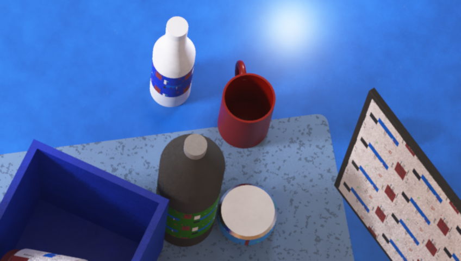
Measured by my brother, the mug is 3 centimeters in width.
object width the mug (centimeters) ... 3
